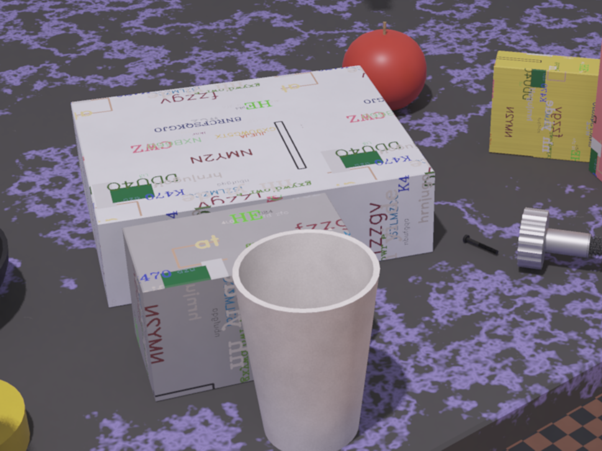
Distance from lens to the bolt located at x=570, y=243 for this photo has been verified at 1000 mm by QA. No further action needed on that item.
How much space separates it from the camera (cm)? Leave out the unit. 100
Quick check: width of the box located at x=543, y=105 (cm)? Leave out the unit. 9.5
